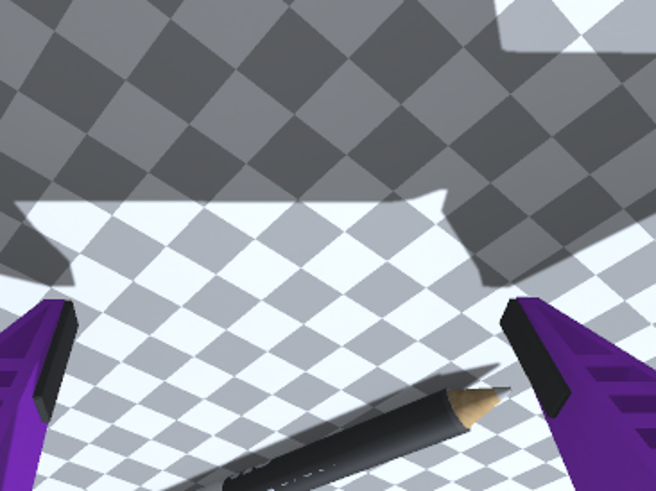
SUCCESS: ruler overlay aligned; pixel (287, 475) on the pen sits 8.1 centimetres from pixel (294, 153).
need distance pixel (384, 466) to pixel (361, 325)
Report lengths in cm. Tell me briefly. 5.5 centimetres
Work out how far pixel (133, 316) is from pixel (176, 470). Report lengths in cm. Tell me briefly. 5.7 centimetres
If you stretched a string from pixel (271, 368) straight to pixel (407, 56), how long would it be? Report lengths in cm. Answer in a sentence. I get 6.7 centimetres.
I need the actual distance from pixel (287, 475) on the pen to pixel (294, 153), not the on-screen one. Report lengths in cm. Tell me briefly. 8.1 centimetres, as you mentioned.
